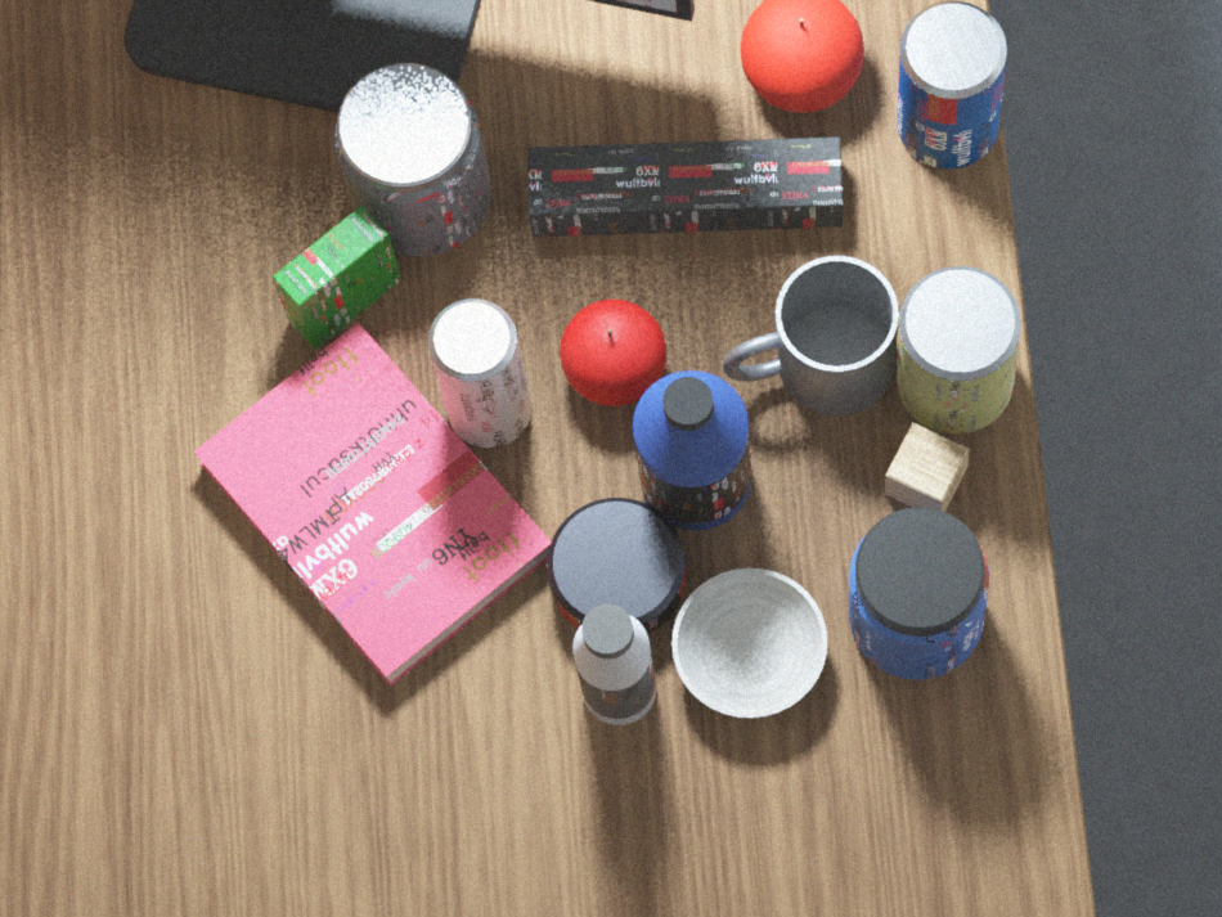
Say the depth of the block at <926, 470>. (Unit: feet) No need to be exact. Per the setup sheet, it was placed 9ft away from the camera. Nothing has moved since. 9ft
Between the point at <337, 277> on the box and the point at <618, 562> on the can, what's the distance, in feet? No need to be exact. 1ft
